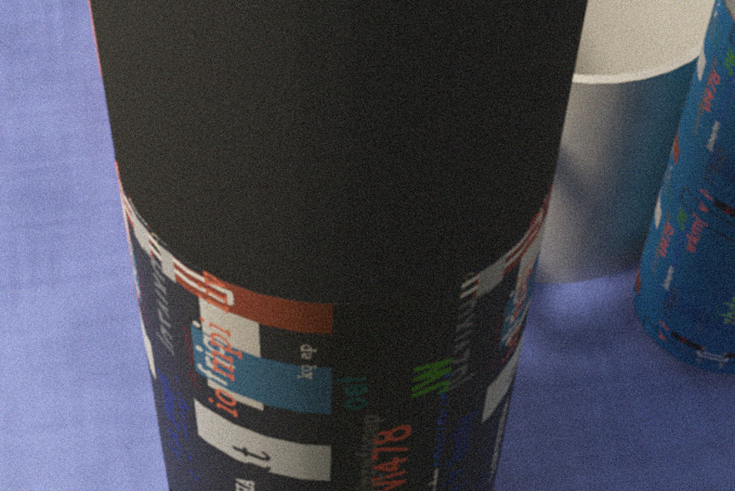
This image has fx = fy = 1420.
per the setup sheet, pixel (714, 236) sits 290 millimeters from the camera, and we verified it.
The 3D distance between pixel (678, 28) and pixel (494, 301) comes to 155 millimeters.
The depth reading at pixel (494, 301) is 206 millimeters.
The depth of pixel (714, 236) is 290 millimeters.
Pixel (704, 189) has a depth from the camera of 285 millimeters.
